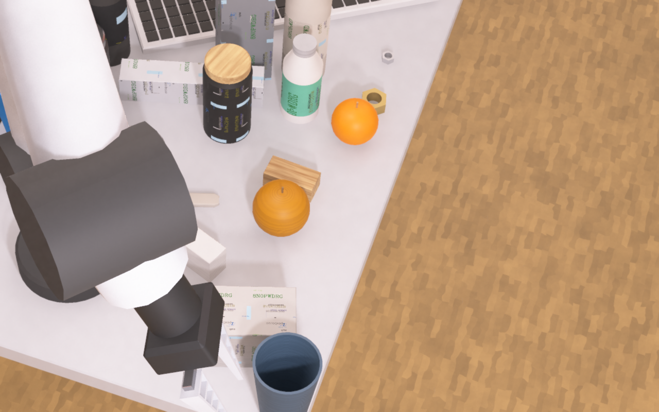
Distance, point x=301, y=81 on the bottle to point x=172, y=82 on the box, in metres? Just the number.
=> 0.174
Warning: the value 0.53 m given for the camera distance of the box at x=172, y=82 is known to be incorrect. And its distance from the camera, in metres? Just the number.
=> 1.641
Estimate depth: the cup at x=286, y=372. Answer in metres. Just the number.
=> 1.406
